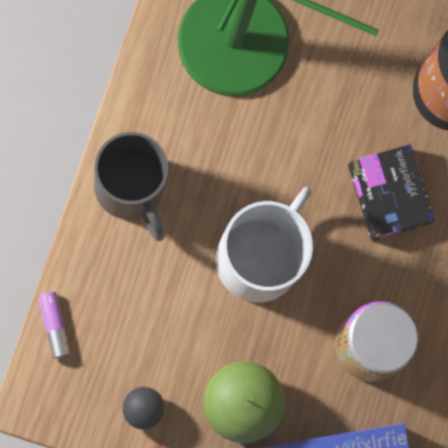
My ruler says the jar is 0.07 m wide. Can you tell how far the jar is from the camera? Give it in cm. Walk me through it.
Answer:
Physical size = 7.0 cm (as stated)
Endpoints: (339, 360), (415, 322)
Apparent size = sqrt((415 - 339)**2 + (360 - 322)**2) = 85 px
Focal length ~ 1960 px
Depth = focal length * physical size / apparent size = 1960 * 7.0 / 85 = 161.4 cm
